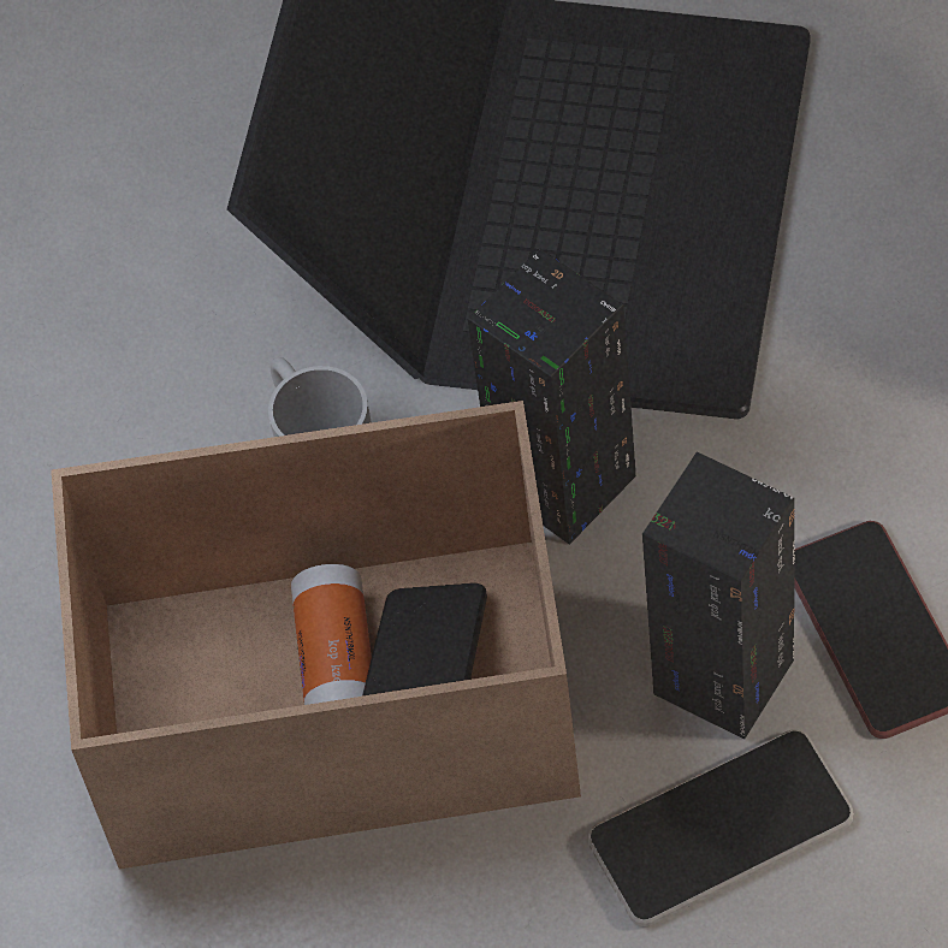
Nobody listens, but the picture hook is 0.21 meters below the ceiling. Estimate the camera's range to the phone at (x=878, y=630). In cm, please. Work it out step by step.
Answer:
Actual size ≈ 7.3 cm
Opposite edges: (829, 653), (924, 604)
Apparent size = √((924 - 829)² + (653 - 604)²) = 107 px
Focal length ≈ 3390 px
Distance = focal length · actual size / apparent size = 3390 · 7.3 / 107 = 231.3 cm
